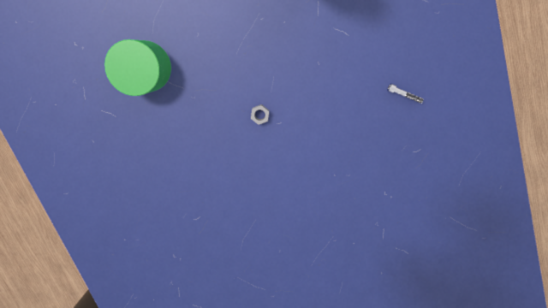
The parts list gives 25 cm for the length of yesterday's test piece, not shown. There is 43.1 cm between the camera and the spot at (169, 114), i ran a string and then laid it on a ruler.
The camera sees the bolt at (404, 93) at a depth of 41 cm.
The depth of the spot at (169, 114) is 43.1 cm.
